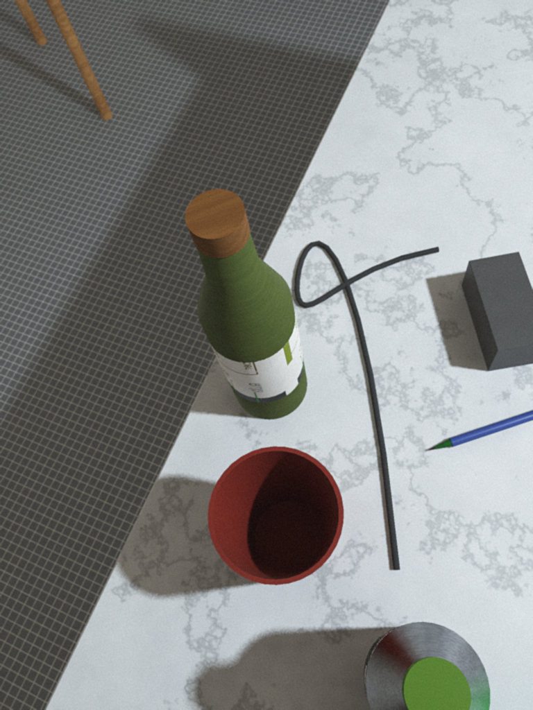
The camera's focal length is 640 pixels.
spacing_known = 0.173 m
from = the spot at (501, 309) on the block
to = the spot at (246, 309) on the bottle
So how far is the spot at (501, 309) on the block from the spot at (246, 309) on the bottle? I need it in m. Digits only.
0.173
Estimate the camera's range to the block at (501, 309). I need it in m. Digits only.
0.376
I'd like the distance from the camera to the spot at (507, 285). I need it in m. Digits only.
0.382
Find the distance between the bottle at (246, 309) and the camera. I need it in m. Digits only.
0.285
